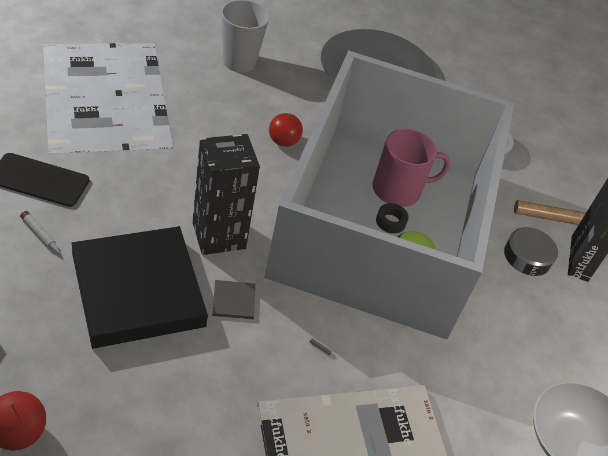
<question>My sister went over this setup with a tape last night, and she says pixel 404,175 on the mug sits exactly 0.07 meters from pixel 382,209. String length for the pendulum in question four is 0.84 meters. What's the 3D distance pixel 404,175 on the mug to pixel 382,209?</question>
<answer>0.07 meters.</answer>
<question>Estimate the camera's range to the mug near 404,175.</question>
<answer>1.41 meters.</answer>
